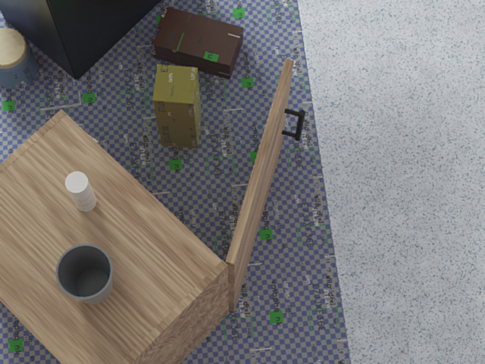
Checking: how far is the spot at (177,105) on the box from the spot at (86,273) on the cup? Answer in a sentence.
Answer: Measured point to point, the spot at (177,105) on the box and the spot at (86,273) on the cup are 0.4 meters apart.
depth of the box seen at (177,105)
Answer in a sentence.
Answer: The box seen at (177,105) is at a depth of 1.59 meters.
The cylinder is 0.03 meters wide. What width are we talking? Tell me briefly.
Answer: The true width of the cylinder is 0.03 meters.
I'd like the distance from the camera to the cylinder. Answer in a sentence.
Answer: Along the camera's viewing axis, the cylinder is 1.3 meters out.
